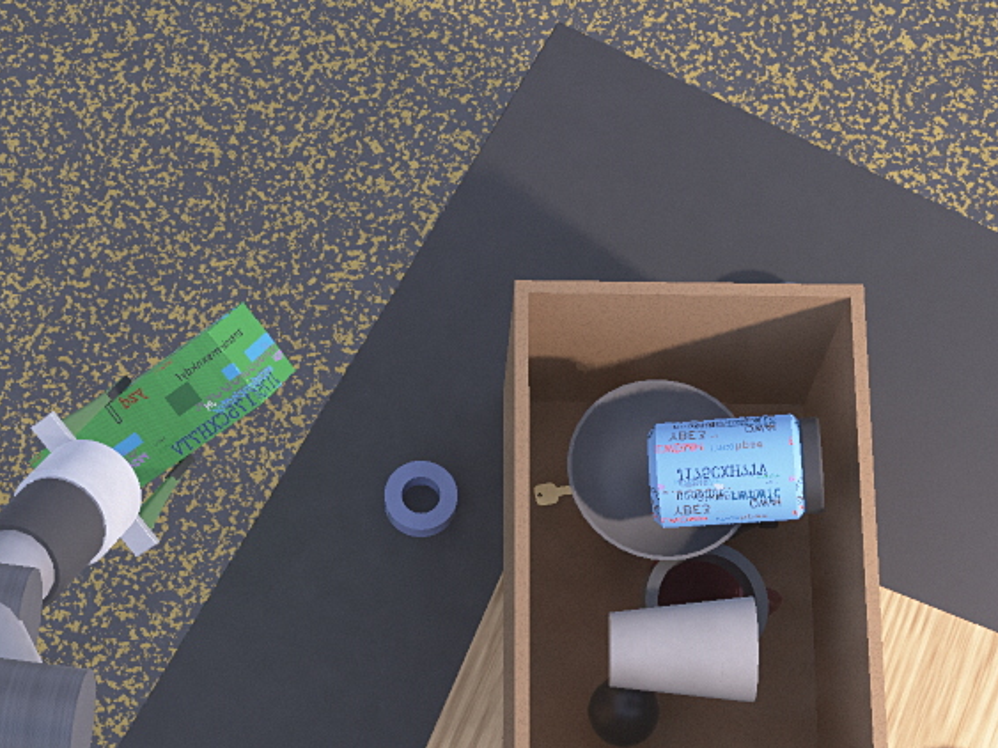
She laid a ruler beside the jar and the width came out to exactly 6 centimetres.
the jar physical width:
6 centimetres
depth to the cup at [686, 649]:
133 centimetres
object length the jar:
10 centimetres
